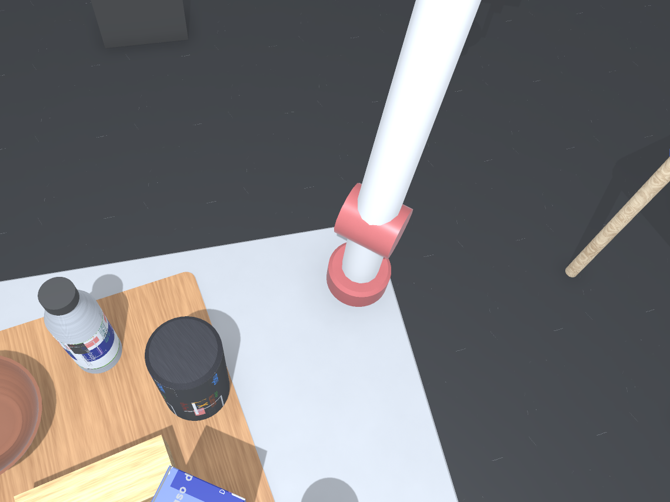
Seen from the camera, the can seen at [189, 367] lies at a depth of 54 cm.
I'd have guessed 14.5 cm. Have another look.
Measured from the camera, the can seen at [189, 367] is 54 cm away.
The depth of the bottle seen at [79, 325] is 55.6 cm.
